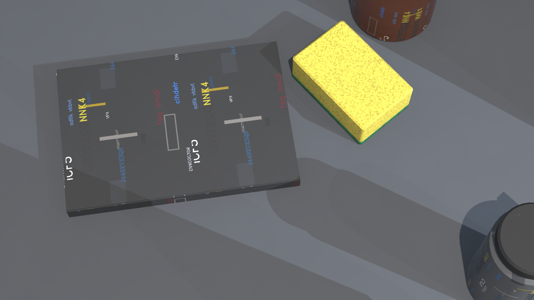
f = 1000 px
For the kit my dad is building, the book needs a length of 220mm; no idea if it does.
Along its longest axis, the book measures 222mm.
